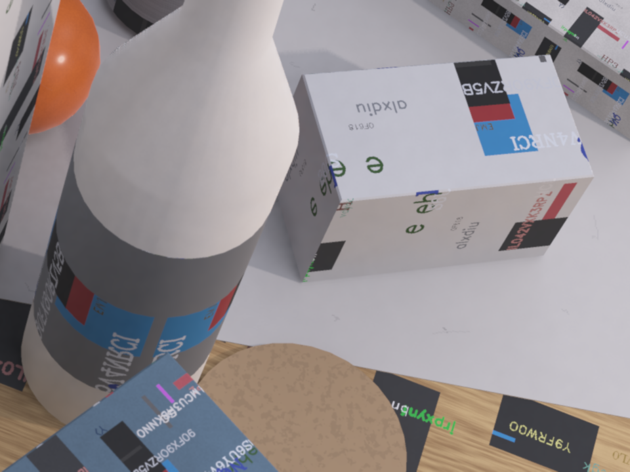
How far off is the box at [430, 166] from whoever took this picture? 36.9in.
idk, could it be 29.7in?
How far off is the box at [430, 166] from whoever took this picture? 36.9in.
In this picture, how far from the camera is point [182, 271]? 31.5in.
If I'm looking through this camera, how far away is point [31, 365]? 35.7in.
